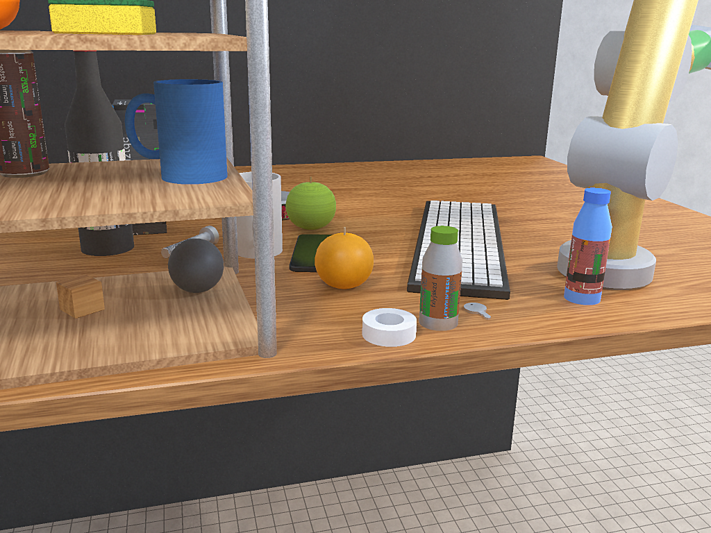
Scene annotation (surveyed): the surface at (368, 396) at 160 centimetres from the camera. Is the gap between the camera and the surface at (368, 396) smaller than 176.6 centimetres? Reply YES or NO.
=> YES
